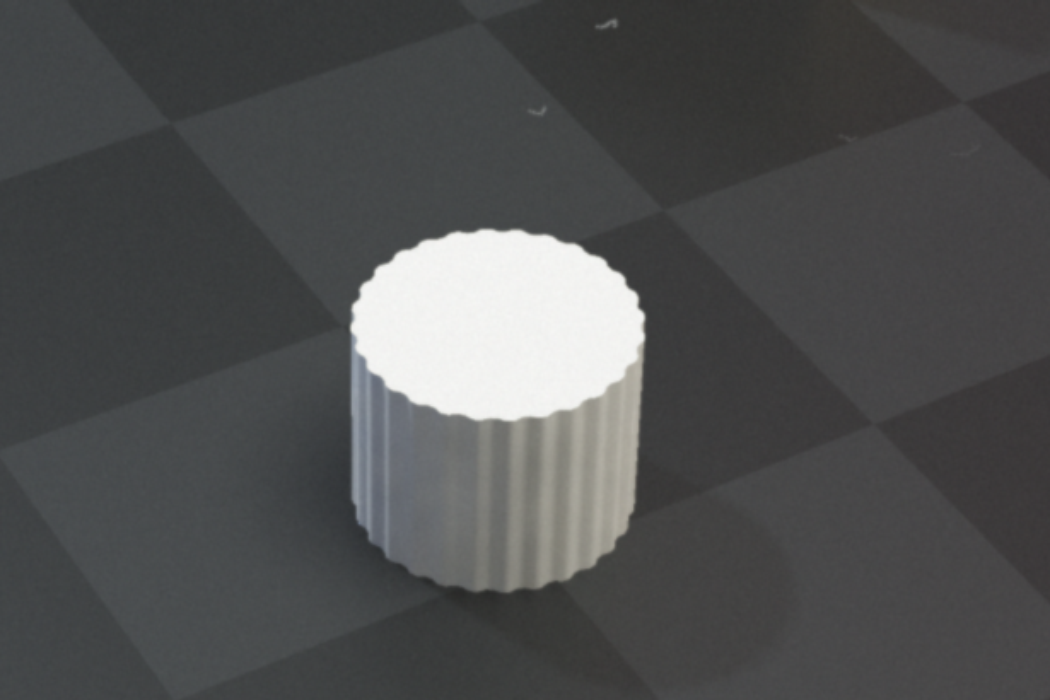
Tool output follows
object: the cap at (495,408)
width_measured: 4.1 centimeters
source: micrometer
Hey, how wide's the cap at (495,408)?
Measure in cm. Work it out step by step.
Physical size = 4.1 cm (from the question)
Answer: 4.1 cm
